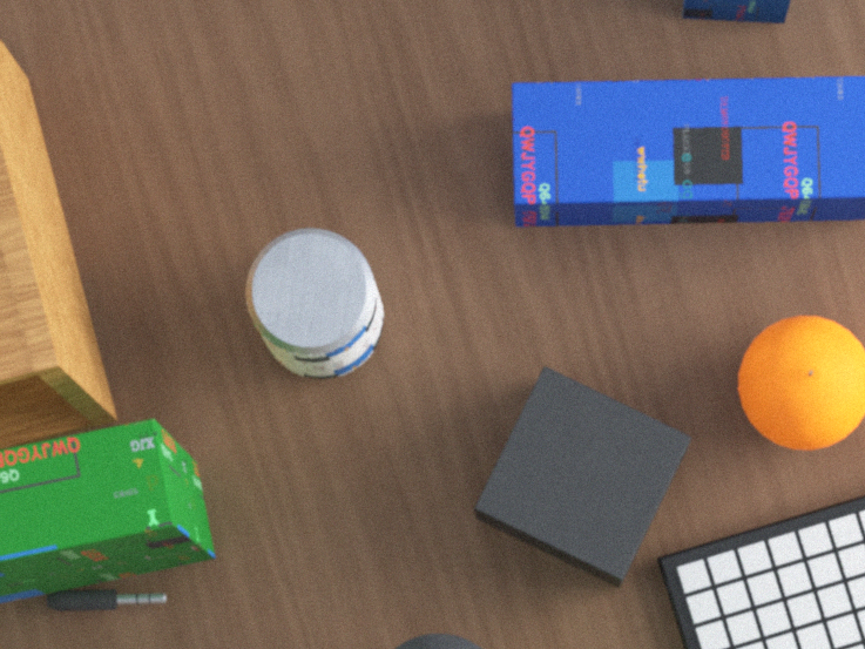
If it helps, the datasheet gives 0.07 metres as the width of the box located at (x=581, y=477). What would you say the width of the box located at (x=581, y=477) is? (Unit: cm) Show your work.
True size = 7.0 cm (your figure)
No estimate is needed, so the answer is 7.0 cm.
